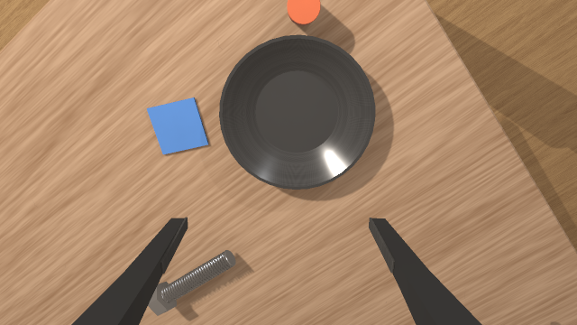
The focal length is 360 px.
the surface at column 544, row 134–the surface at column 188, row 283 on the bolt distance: 52 inches.
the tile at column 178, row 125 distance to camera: 14 inches.
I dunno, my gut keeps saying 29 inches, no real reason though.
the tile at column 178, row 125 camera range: 14 inches.
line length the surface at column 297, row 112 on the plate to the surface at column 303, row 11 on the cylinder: 4 inches.
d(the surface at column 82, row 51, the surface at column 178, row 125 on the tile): 4 inches.
